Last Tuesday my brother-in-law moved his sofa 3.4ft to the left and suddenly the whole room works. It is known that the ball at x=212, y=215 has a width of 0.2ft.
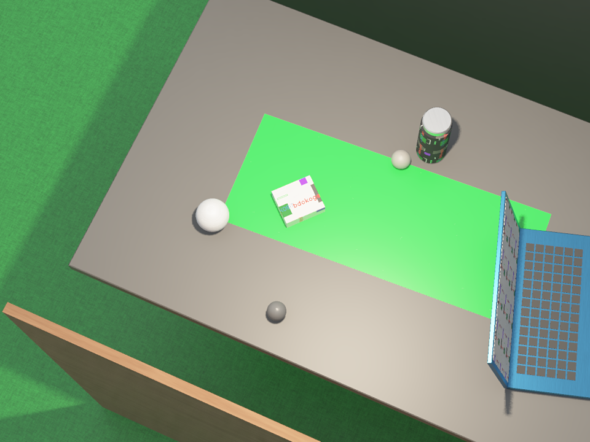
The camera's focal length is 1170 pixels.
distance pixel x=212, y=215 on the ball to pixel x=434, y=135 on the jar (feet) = 1.4
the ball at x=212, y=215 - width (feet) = 0.2
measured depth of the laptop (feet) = 7.1
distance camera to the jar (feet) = 7
